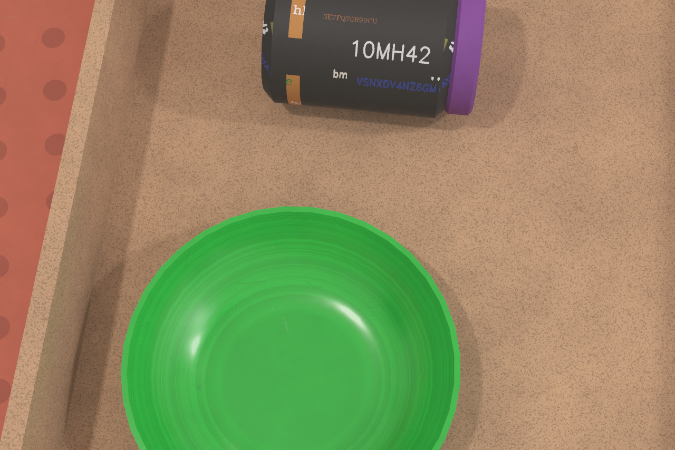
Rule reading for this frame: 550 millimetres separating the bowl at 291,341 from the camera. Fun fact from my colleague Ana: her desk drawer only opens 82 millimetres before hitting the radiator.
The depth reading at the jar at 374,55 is 538 millimetres.
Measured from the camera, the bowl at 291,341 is 550 millimetres away.
